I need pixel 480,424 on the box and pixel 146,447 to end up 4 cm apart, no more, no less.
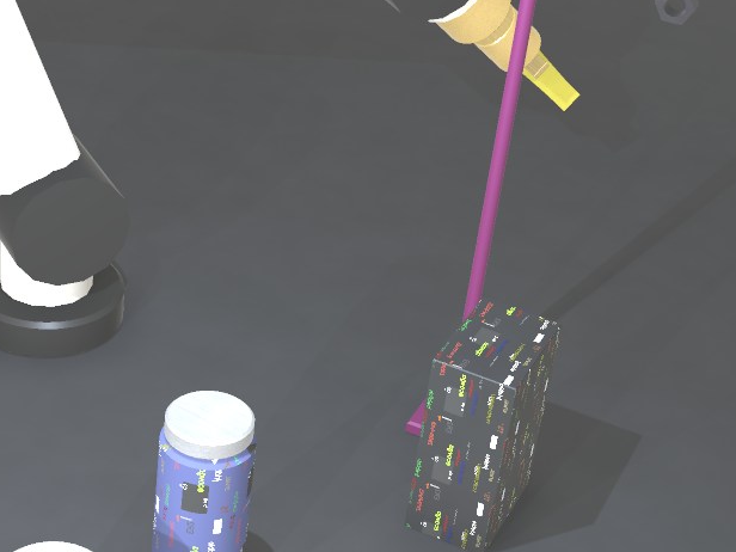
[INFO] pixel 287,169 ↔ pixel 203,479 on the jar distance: 66 cm.
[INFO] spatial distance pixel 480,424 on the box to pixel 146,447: 28 cm.
